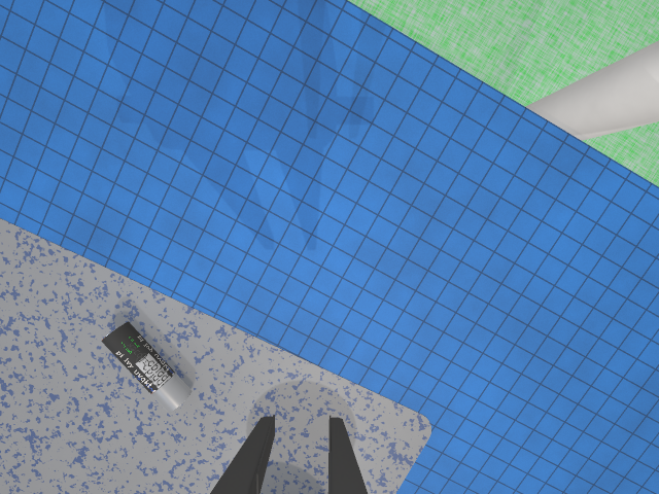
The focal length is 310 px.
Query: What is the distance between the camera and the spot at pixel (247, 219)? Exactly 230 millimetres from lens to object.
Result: 230 millimetres
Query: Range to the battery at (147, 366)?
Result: Roughly 227 millimetres
